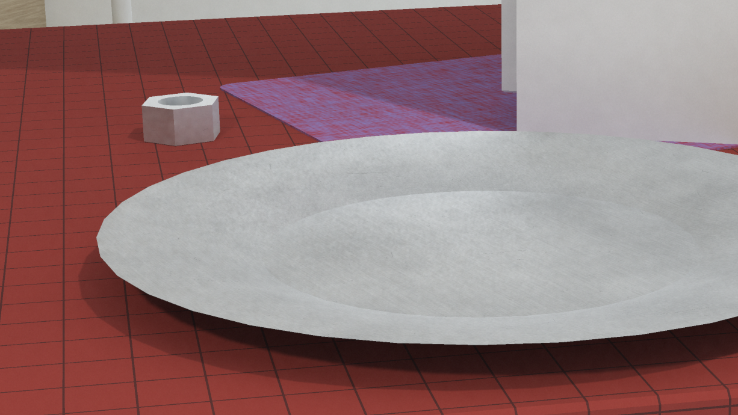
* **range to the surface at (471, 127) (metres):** 0.81
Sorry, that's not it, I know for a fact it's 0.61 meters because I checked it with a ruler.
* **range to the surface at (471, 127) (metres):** 0.61
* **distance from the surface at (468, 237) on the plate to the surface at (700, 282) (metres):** 0.07
